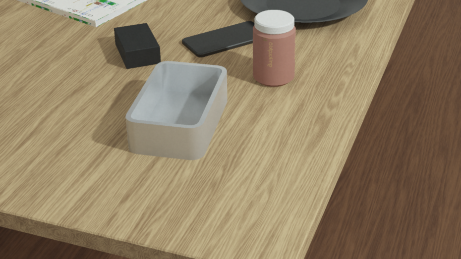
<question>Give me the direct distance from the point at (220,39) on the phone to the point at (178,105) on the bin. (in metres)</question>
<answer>It's about 0.22 meters.</answer>
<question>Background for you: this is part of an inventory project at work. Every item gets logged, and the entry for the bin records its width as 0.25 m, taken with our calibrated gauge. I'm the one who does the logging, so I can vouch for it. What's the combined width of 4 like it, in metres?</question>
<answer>That comes to 1 meter.</answer>
